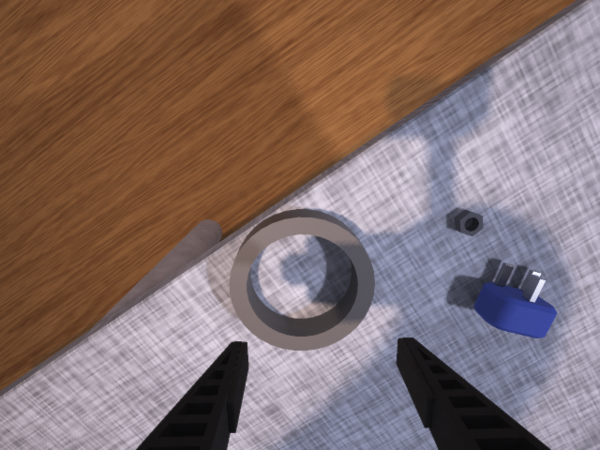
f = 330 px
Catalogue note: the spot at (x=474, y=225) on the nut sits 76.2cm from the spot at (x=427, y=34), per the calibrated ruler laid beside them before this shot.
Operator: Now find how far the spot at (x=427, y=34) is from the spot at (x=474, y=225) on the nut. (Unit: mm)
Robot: 762
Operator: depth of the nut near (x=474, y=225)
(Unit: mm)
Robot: 191
